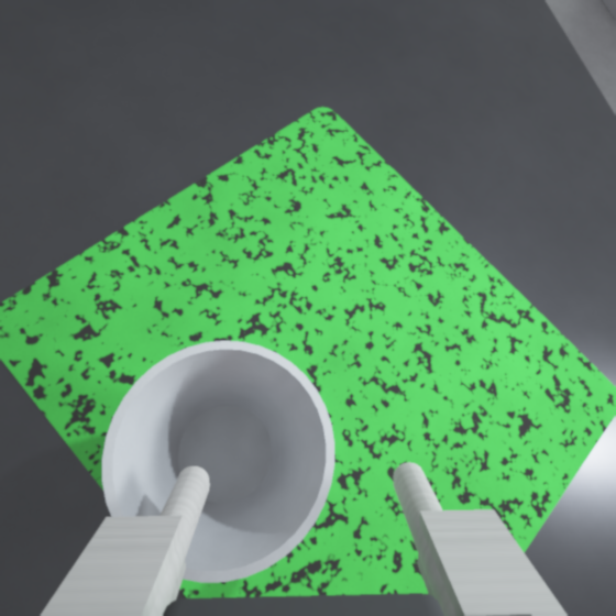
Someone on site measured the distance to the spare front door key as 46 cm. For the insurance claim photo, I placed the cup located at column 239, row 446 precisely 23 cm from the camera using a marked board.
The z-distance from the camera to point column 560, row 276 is 31.4 cm.
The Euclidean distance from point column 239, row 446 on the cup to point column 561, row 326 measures 23.7 cm.
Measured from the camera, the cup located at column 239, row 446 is 23 cm away.
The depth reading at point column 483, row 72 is 37.3 cm.
